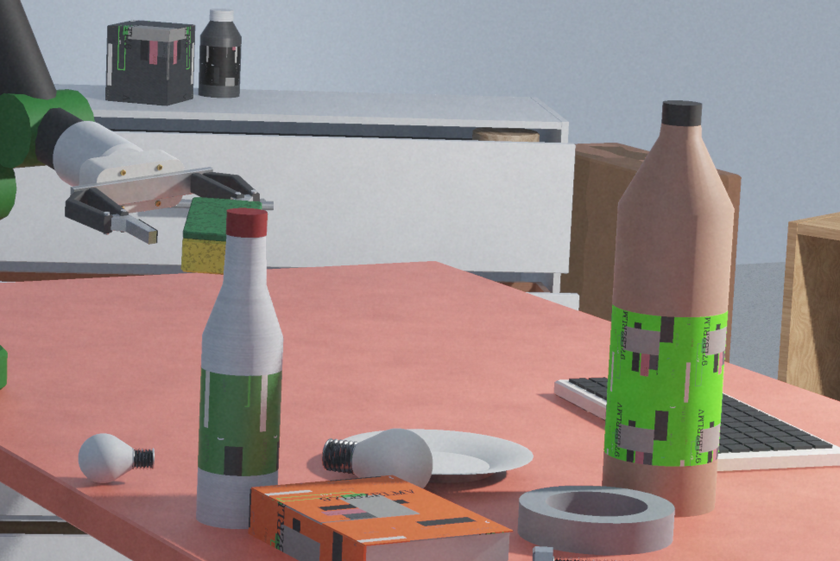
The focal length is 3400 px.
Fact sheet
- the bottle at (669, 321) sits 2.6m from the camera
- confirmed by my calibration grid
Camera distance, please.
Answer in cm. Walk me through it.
Distance from the camera ≈ 260.0 cm (as stated)
There's nothing to calculate: the depth is 260.0 cm.
